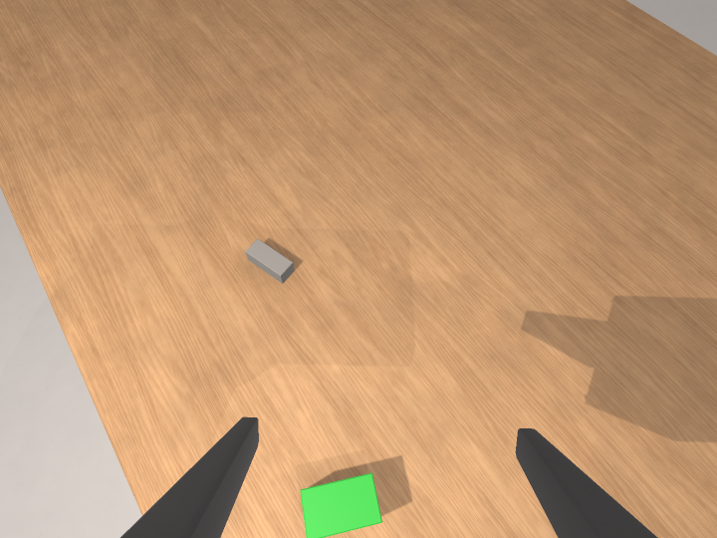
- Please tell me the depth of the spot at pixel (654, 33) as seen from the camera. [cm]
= 83.1
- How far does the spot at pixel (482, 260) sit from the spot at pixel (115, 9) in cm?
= 81.8
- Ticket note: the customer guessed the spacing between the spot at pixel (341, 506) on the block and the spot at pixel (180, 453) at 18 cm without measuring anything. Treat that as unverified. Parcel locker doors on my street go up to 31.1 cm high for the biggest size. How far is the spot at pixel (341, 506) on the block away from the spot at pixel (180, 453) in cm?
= 18.5
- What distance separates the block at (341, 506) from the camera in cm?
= 37.1
